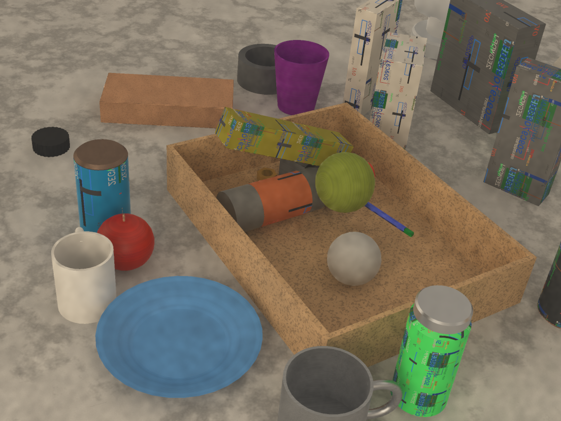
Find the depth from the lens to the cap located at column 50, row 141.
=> Approximately 115.1 centimetres.
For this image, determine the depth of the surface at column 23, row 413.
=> It's 78.9 centimetres away.
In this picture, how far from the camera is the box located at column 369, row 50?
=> Maybe 124 centimetres.
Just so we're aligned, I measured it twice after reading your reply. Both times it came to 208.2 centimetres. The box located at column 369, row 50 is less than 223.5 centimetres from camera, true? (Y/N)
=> Y
